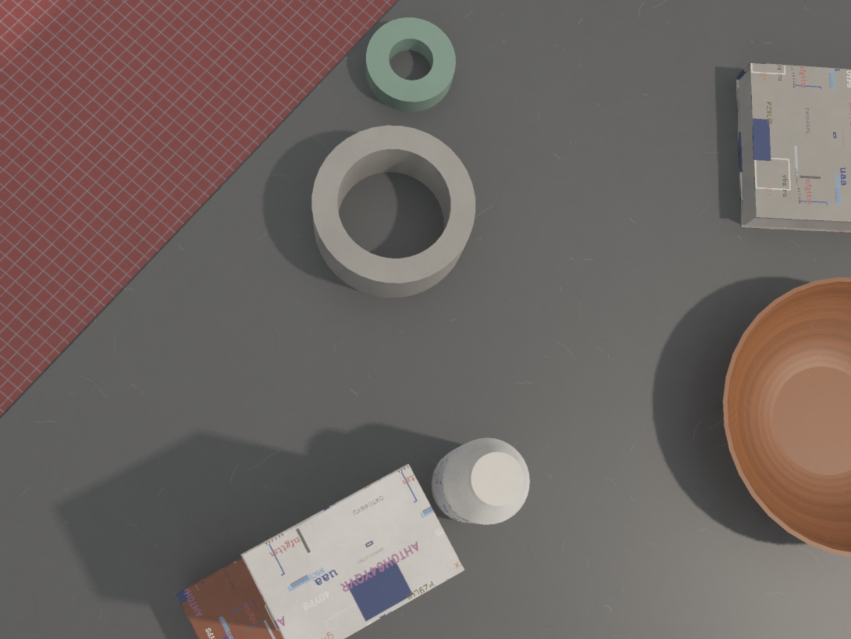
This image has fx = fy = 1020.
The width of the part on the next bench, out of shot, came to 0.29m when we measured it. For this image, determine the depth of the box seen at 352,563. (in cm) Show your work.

True span ~ 9.5 cm
Endpoints: (269, 610), (437, 518)
Apparent span = sqrt((437 - 269)**2 + (610 - 518)**2) = 192 px
Depth = focal length * true span / apparent span = 1020 * 9.5 / 192 = 50.5 cm
